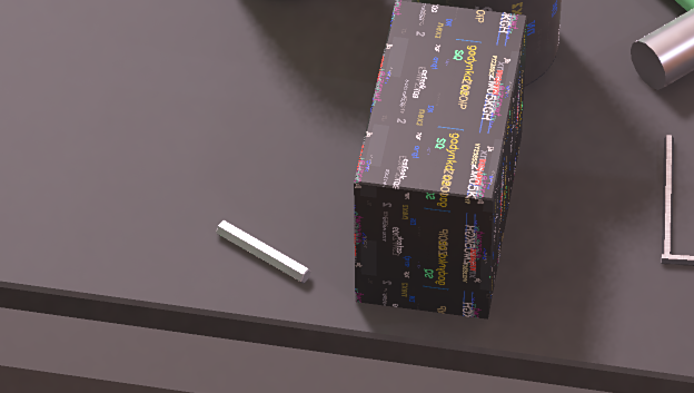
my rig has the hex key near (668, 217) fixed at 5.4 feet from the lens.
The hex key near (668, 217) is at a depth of 5.4 feet.
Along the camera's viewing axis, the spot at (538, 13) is 5.5 feet out.
